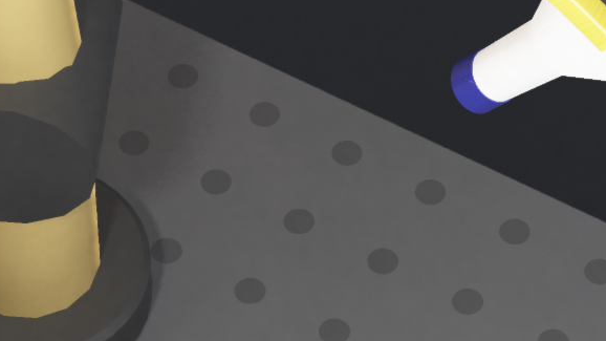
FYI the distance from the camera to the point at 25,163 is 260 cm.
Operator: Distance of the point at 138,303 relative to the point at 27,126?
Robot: 21 cm
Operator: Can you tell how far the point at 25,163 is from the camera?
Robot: 260 cm
